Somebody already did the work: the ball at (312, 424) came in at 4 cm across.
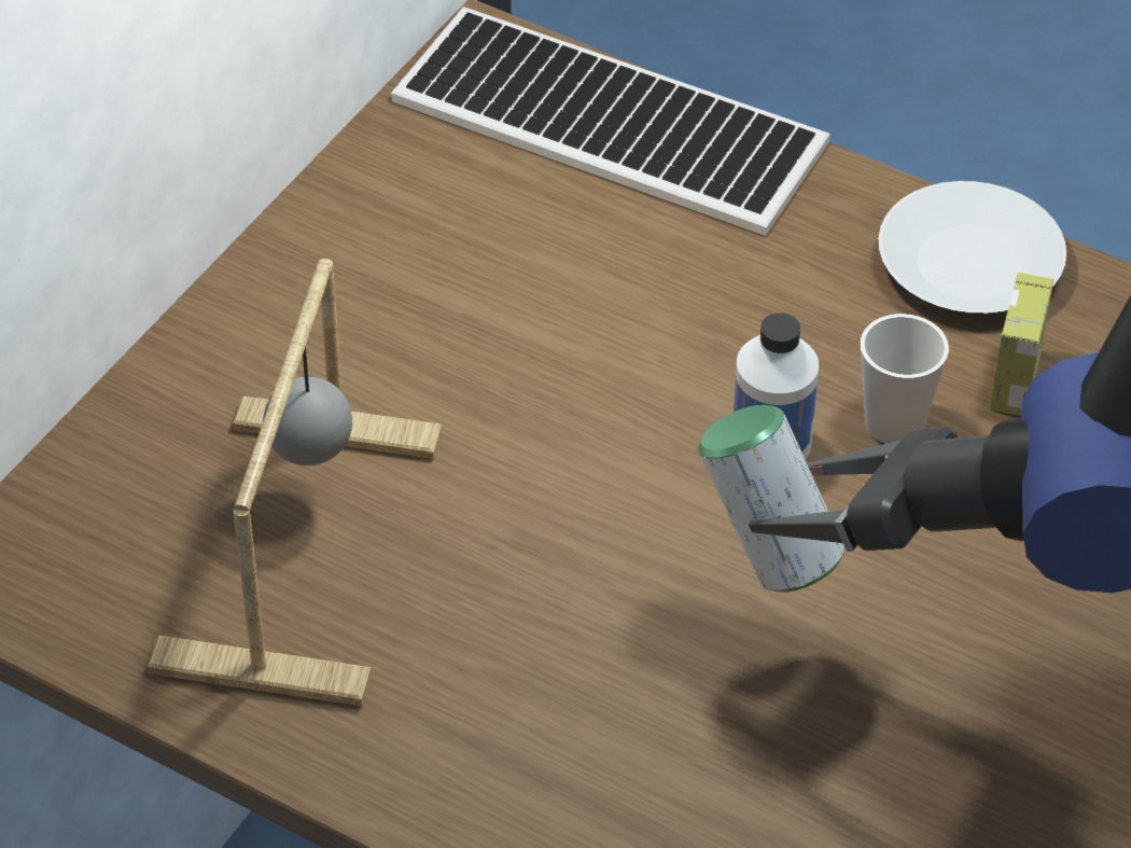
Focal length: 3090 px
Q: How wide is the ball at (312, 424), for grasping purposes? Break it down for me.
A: Physical size: about 4.0 cm (as stated)
So the width is 4.0 cm.
